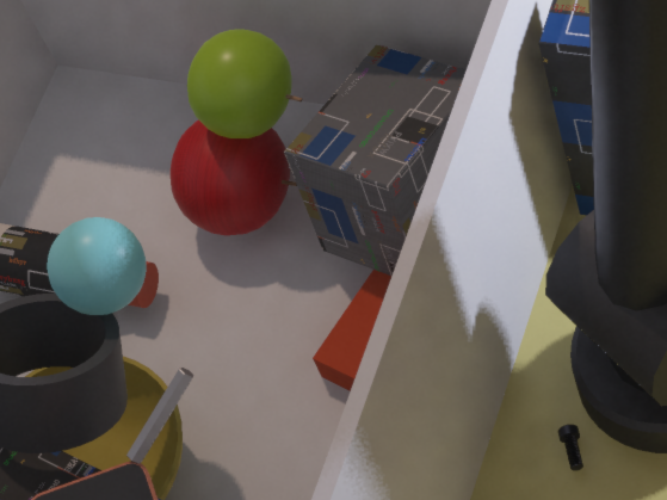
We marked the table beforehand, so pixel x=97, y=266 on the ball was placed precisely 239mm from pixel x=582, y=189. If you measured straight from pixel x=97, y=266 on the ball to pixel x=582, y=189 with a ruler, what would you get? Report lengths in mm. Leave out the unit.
239
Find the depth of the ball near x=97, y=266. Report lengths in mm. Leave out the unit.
885
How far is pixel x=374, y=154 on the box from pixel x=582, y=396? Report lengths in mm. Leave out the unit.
143
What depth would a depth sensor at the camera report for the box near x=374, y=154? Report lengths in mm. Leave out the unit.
934
